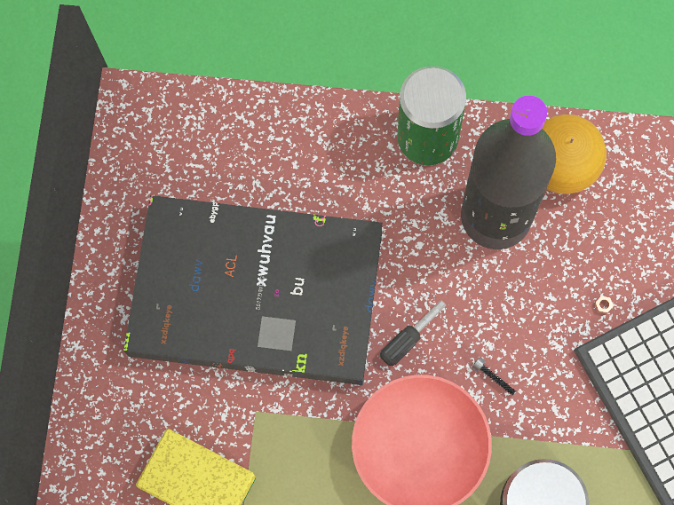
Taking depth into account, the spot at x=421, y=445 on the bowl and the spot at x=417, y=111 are 1 ft apart.
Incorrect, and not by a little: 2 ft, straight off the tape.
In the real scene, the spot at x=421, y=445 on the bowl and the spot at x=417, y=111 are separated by 2 ft, point to point.
